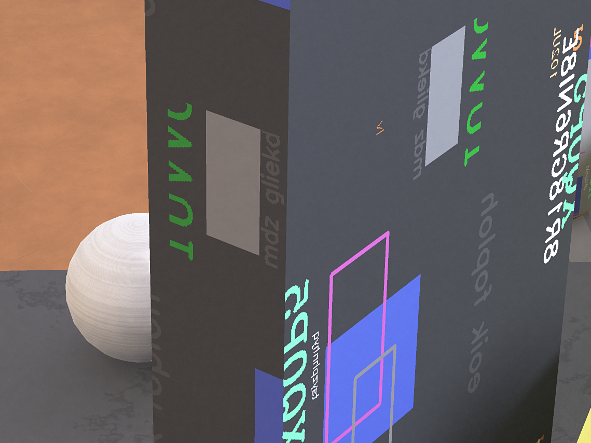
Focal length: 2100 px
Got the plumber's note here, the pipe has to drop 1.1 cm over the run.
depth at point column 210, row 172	65 cm
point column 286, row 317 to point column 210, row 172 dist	5.1 cm
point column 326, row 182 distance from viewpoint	65.2 cm
